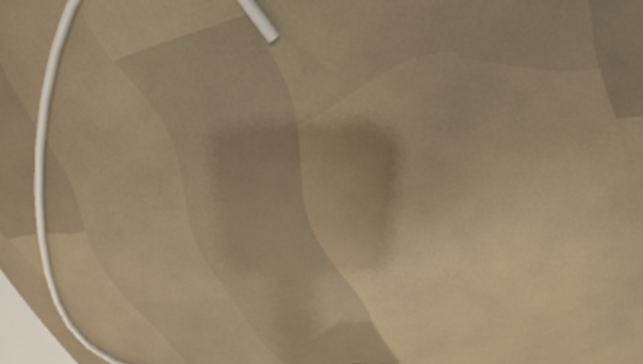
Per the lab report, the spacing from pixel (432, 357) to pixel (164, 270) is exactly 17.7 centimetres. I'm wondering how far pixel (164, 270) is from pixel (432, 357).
17.7 centimetres.
